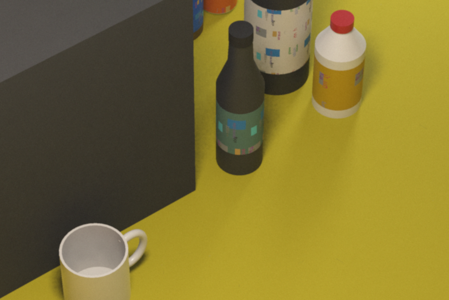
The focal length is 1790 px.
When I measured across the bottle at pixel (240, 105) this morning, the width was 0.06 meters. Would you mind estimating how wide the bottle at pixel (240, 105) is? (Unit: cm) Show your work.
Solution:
Real size ≈ 6.0 cm (as stated)
So the width is 6.0 cm.
